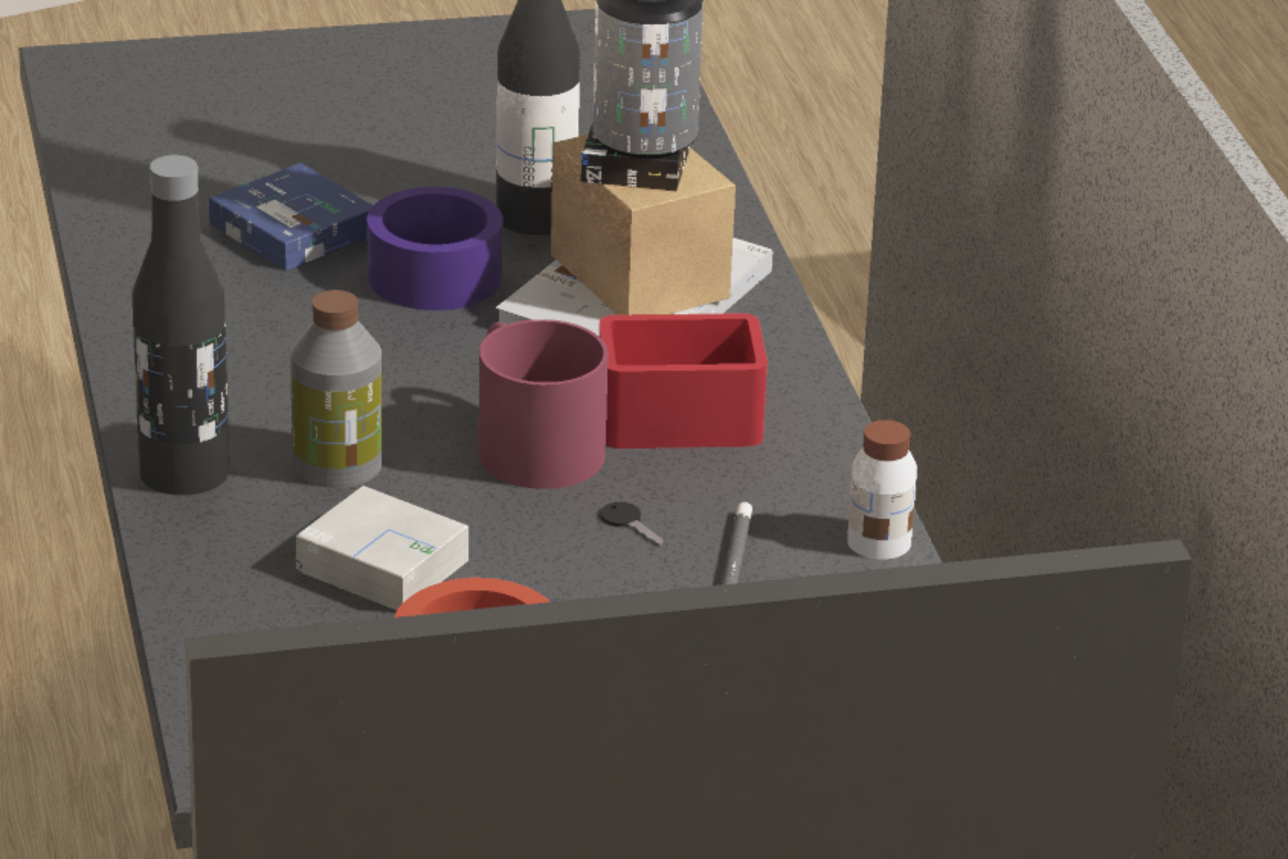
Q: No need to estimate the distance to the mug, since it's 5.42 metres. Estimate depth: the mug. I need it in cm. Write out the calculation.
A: Distance: about 542.0 cm (as stated)
So the depth is 542.0 cm.
